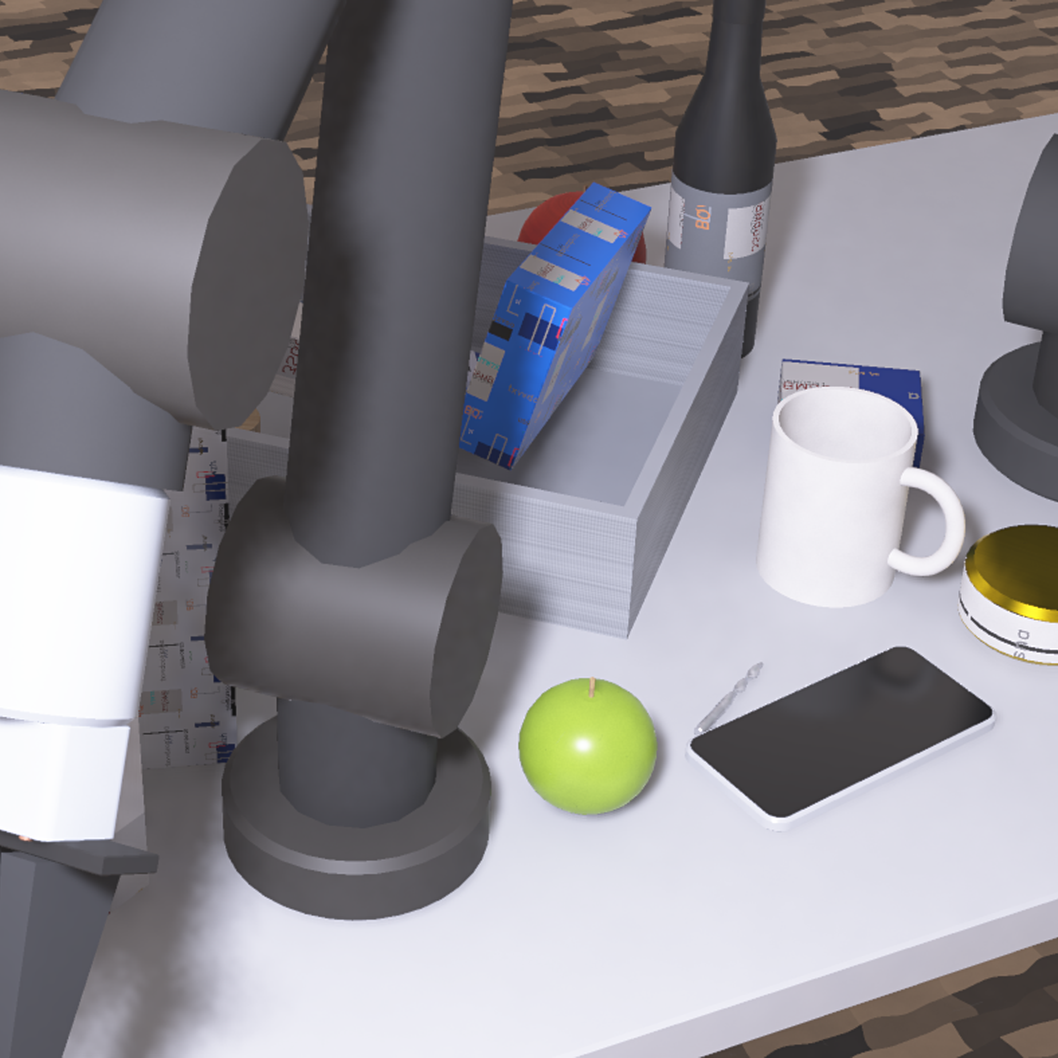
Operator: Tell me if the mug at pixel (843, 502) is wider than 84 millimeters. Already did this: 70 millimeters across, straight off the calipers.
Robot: No.
